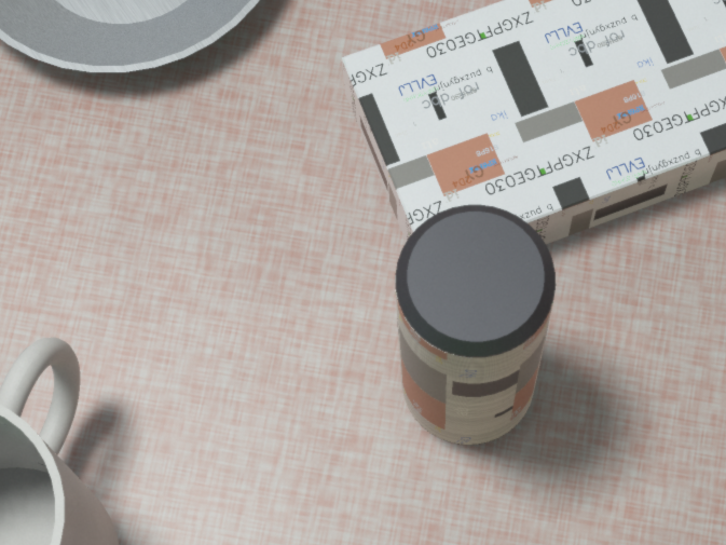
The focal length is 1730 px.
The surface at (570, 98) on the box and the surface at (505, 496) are 16 centimetres apart.
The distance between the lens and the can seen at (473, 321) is 56.2 centimetres.
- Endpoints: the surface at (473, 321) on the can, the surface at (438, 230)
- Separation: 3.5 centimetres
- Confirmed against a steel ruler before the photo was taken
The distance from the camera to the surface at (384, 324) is 74 centimetres.
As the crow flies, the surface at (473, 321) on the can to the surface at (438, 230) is 3.5 centimetres.
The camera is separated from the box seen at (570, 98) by 72.9 centimetres.
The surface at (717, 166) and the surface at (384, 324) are 15.8 centimetres apart.
